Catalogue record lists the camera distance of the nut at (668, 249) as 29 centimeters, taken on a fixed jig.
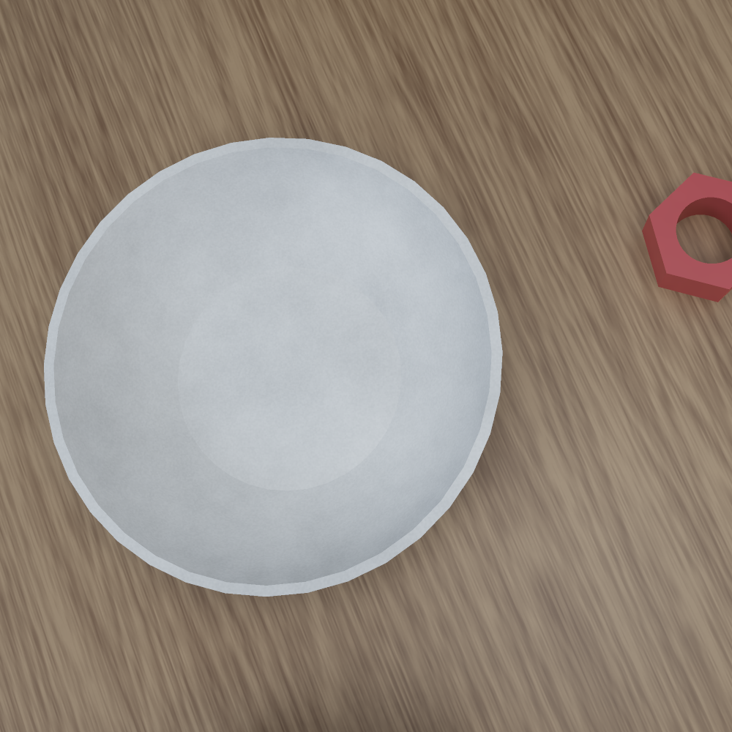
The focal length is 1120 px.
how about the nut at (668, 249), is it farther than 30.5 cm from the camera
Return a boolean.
False
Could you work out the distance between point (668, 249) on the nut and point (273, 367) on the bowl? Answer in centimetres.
About 11 cm.
